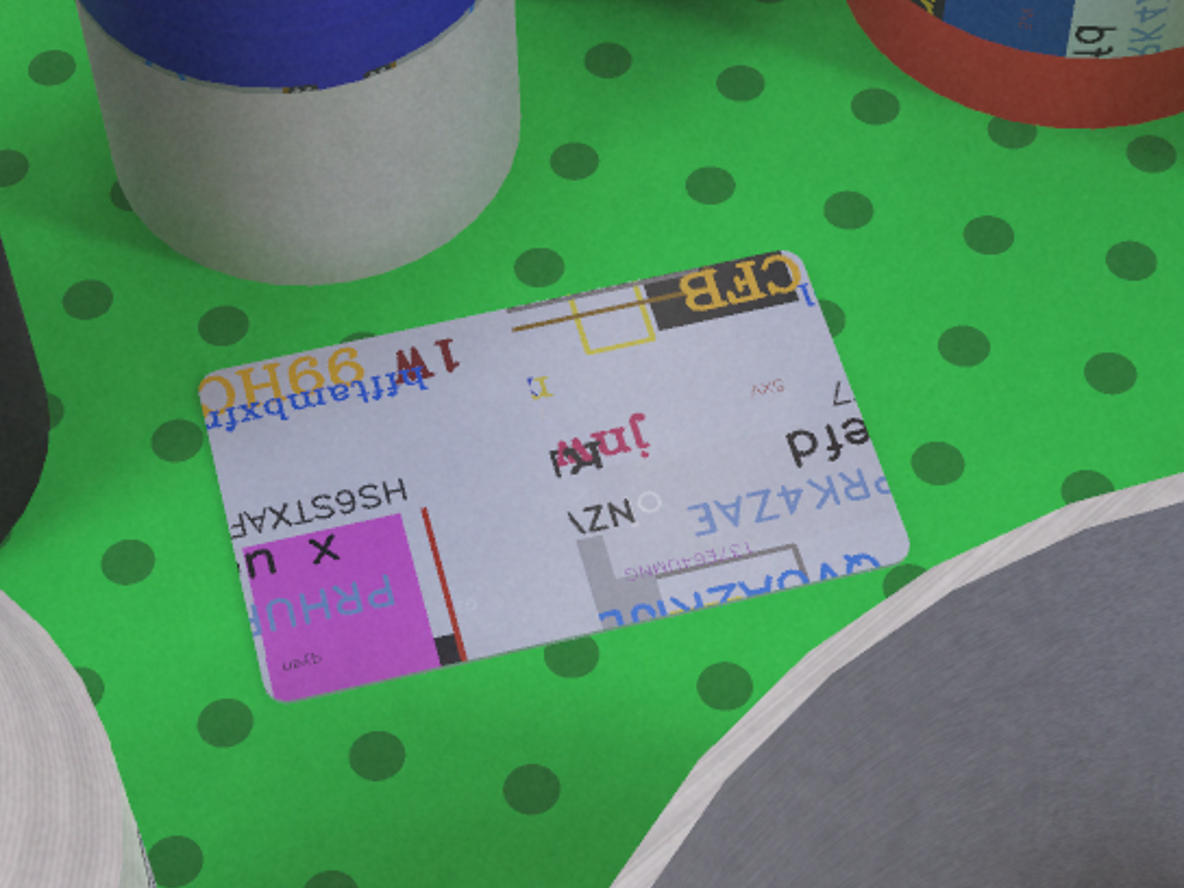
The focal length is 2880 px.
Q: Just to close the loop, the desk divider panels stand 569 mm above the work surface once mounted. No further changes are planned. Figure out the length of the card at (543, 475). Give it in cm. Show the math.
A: Distance from the camera ≈ 38.4 cm
Opposite edges: (233, 541), (853, 401)
Apparent span = √((853 - 233)² + (541 - 401)²) = 636 px
Physical span = distance from the camera × apparent span / focal length = 38.4 × 636 / 2880 = 8.5 cm
